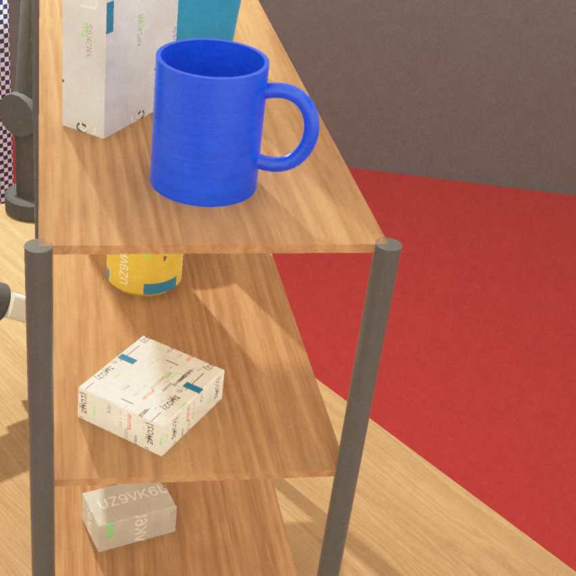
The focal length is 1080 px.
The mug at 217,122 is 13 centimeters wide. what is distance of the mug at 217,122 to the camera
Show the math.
Real span = 13.0 cm, as given
Opposite edges: (152, 120), (319, 127)
Apparent span = sqrt((319 - 152)**2 + (127 - 120)**2) = 167 px
Distance from the camera = focal length * real span / apparent span = 1080 * 13.0 / 167 = 84.1 cm
